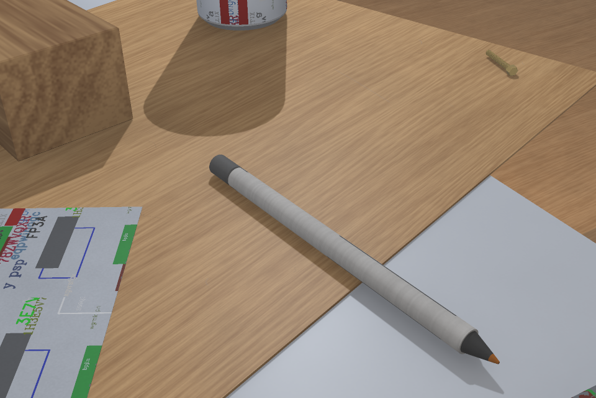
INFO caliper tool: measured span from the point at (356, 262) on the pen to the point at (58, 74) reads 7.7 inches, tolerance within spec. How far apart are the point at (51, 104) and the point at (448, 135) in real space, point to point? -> 8.6 inches.
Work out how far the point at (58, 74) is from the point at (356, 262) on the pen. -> 7.7 inches.
